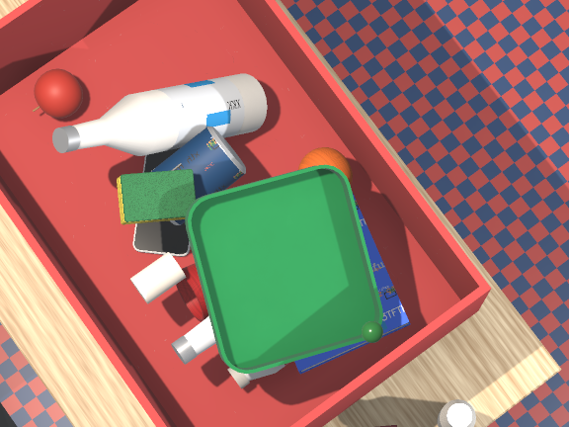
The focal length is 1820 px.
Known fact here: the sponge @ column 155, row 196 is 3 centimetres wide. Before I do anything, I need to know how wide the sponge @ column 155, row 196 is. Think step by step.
Physical span = 3.0 cm (from the question)
So the width is 3.0 cm.
